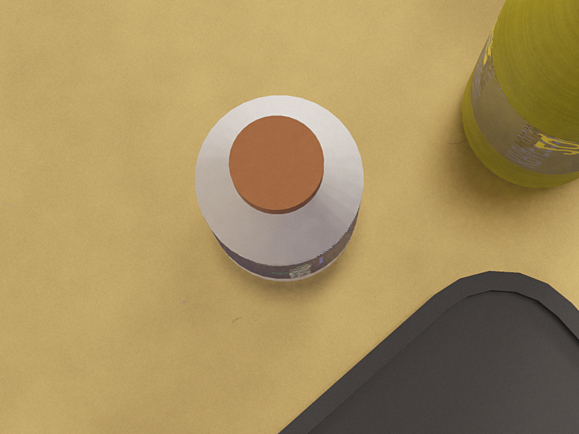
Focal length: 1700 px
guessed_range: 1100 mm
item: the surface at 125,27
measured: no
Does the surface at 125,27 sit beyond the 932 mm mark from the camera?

No

